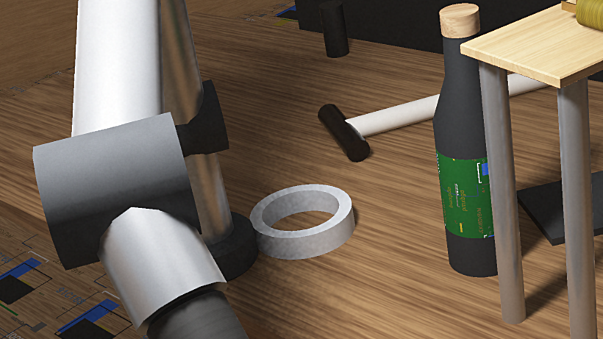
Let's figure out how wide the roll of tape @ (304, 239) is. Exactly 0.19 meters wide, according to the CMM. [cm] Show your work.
Actual span ≈ 19.0 cm, as given
There's nothing to calculate: the width is 19.0 cm.
